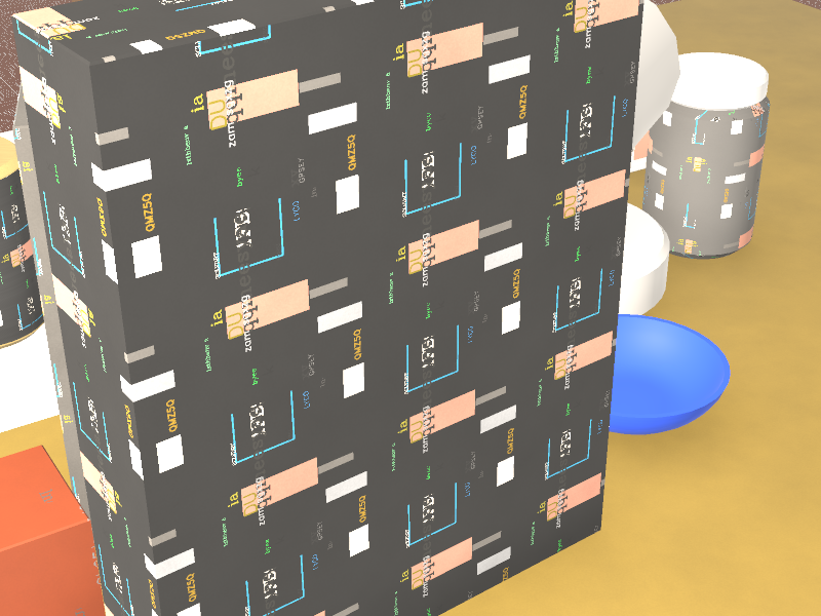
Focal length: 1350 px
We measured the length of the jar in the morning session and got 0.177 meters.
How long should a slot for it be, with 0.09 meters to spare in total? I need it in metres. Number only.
0.267
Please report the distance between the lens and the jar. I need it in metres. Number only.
1.122
